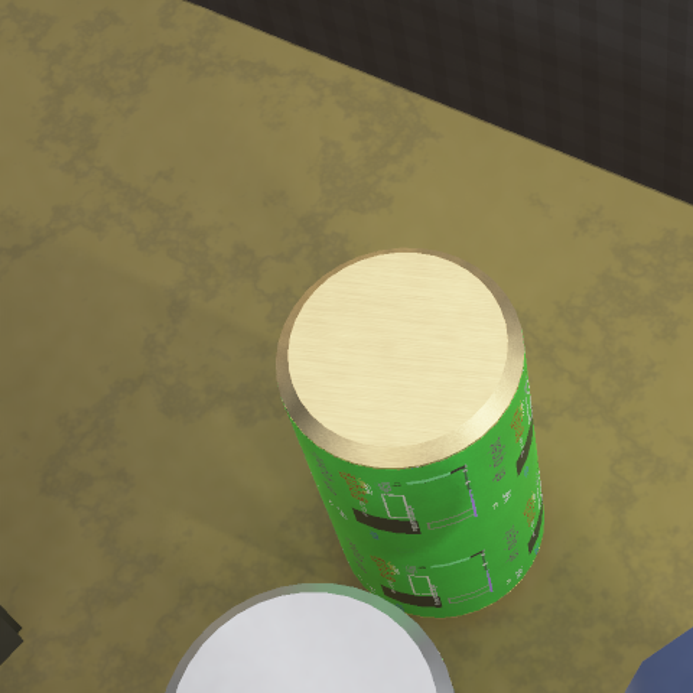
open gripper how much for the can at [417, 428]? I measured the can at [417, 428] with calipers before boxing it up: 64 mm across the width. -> 64 mm
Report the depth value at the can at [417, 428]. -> 425 mm
